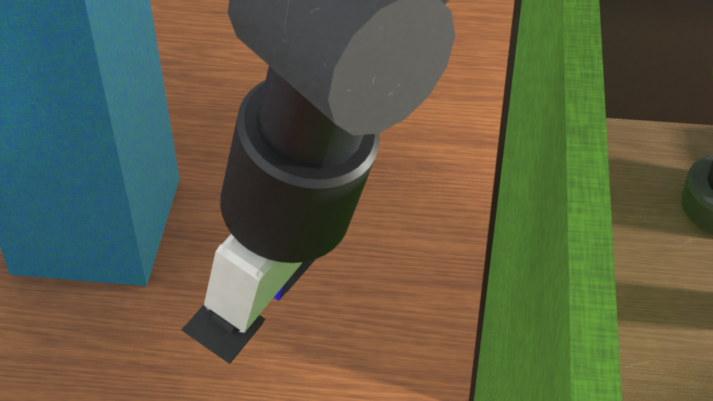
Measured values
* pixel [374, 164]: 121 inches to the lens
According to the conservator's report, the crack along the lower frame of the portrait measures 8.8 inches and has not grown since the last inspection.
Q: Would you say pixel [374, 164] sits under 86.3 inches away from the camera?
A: nope
